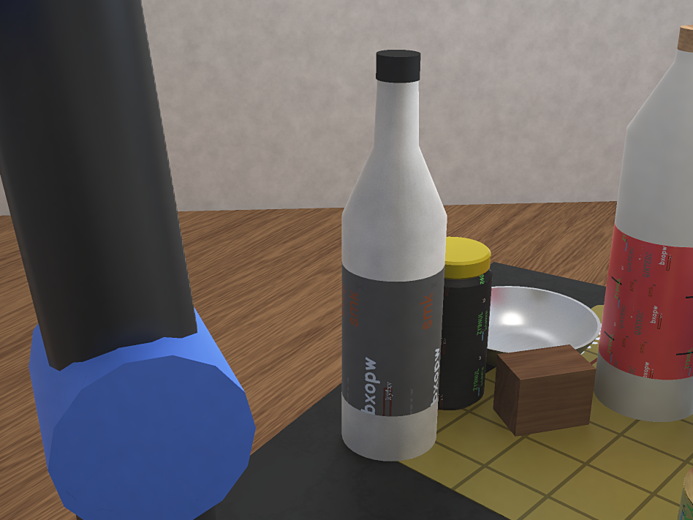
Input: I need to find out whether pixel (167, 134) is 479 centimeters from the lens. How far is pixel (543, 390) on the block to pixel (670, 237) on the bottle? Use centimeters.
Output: 15.3
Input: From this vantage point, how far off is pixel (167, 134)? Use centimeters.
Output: 345.2
